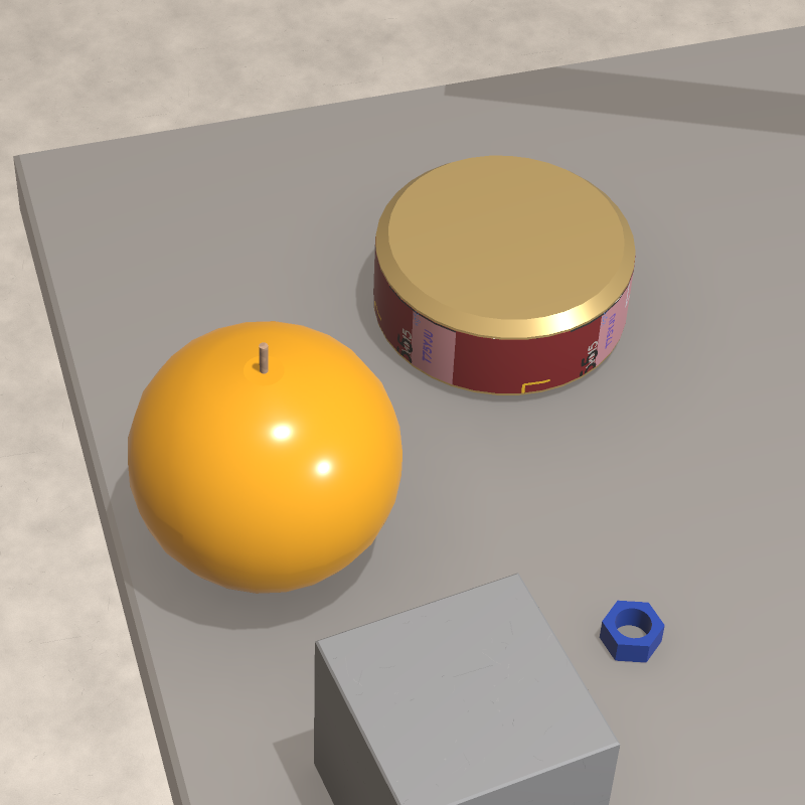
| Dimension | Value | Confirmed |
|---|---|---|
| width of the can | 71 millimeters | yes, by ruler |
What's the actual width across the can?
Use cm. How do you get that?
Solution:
Actual span ≈ 7.1 cm (your figure)
Answer: 7.1 cm
